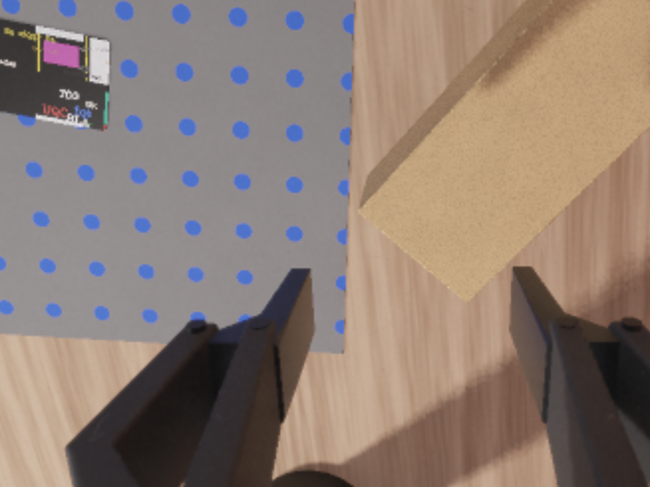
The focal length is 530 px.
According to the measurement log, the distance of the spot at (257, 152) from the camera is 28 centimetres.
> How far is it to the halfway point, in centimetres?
14 centimetres
